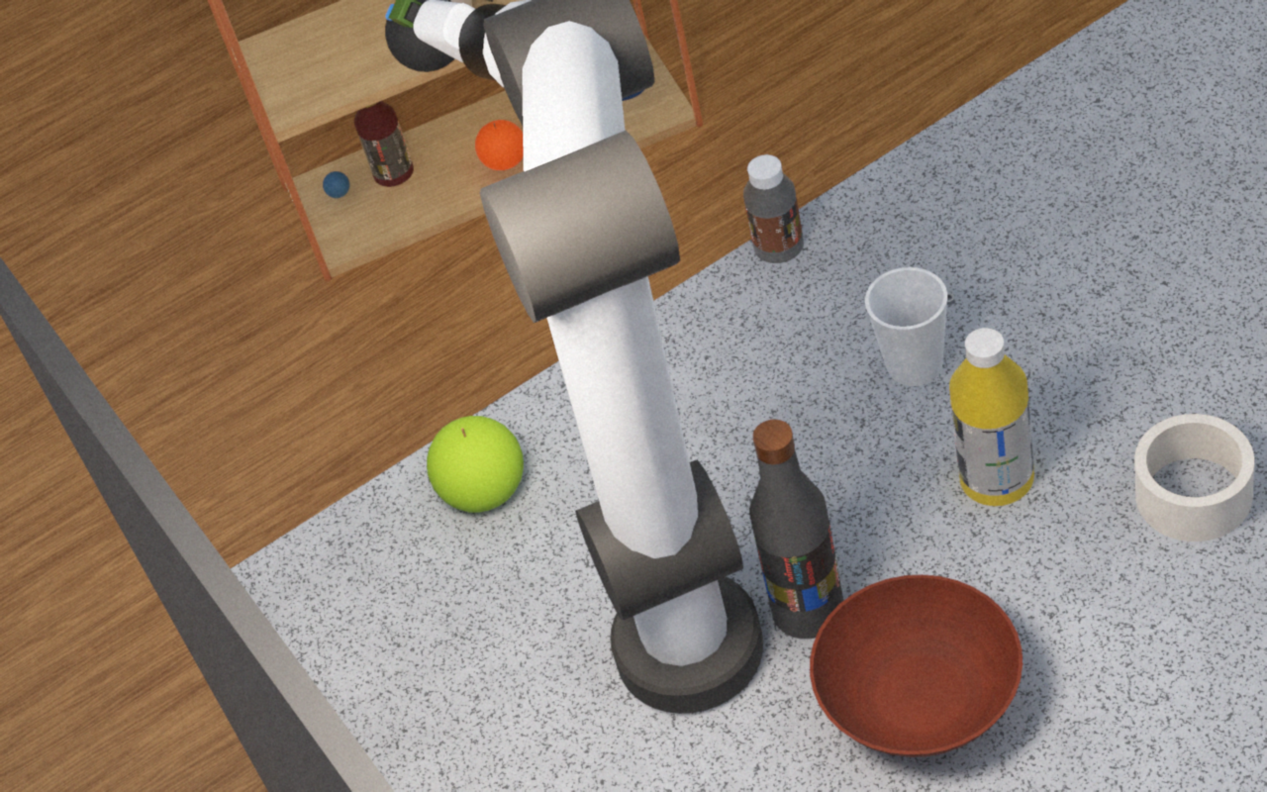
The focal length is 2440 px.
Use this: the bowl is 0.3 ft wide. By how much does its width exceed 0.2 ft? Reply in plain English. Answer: That comes to 0.1 ft.
